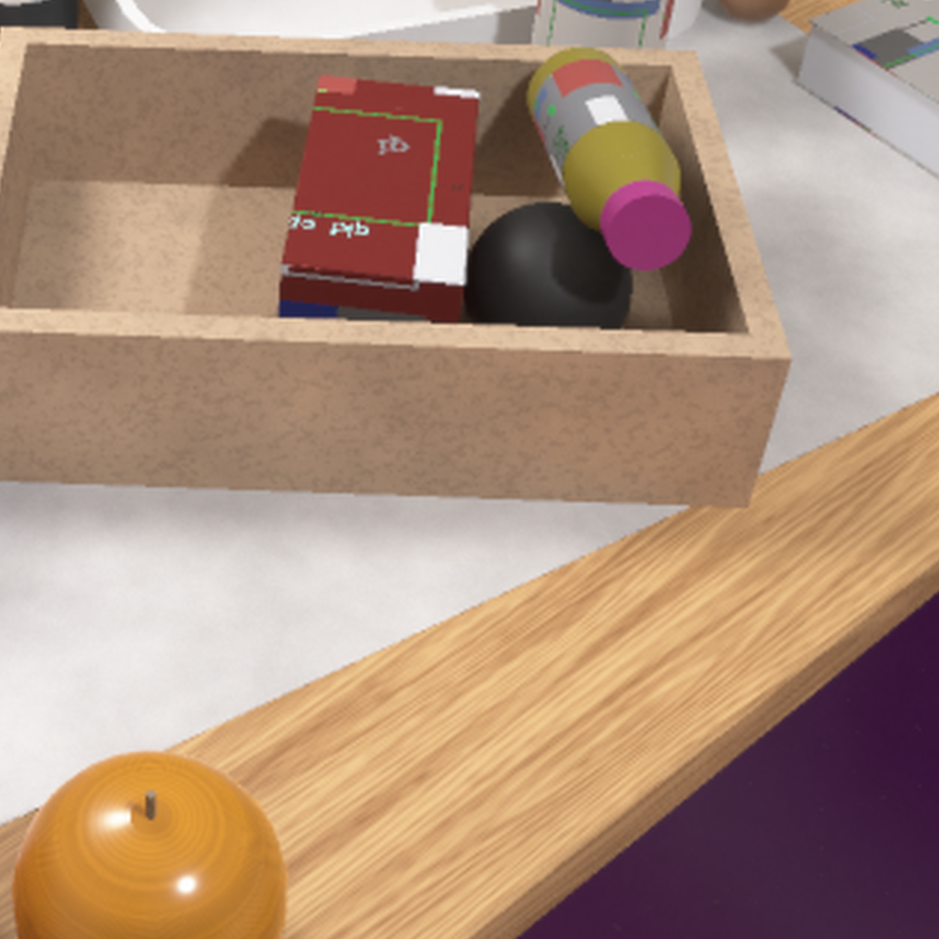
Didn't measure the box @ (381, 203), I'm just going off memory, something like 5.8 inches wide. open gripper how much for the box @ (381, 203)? 2.5 inches
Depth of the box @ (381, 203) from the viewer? 27.9 inches
